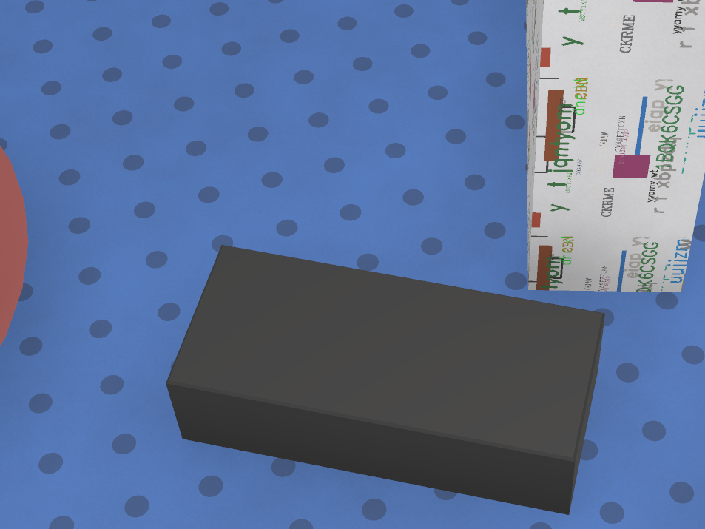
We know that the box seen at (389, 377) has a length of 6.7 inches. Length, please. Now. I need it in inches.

6.7 inches

